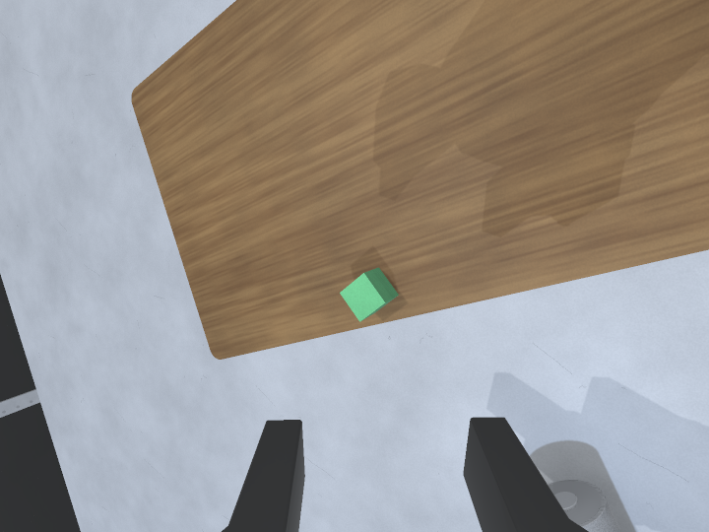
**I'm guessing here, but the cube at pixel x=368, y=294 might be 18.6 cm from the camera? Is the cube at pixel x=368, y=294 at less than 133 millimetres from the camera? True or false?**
false

